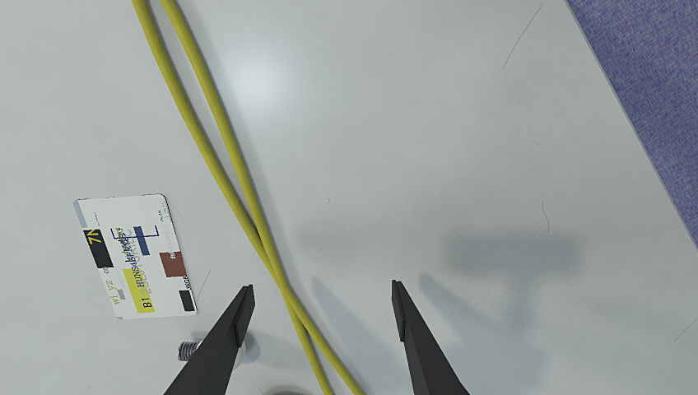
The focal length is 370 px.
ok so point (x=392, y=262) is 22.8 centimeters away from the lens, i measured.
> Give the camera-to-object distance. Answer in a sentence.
Point (x=392, y=262) is at a depth of 22.8 centimeters.
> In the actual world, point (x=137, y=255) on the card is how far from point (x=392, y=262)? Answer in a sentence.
Taking depth into account, point (x=137, y=255) on the card and point (x=392, y=262) are 15.6 centimeters apart.
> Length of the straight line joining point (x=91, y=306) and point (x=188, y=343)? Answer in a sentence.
The straight-line distance between point (x=91, y=306) and point (x=188, y=343) is 6.9 centimeters.
